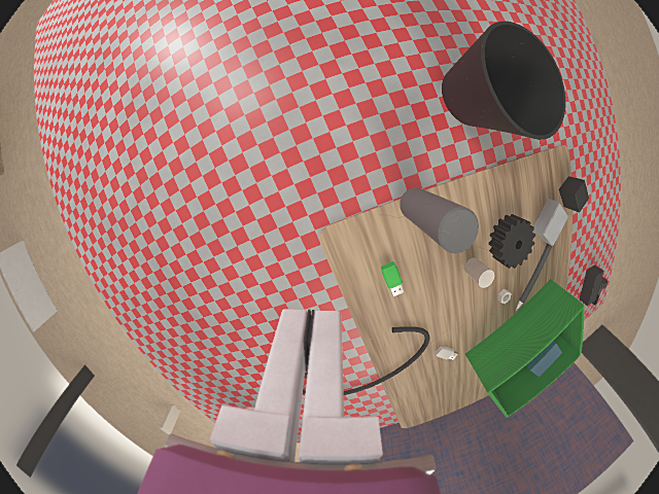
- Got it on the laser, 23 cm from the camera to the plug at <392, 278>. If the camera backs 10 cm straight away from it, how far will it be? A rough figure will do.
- 33 cm.
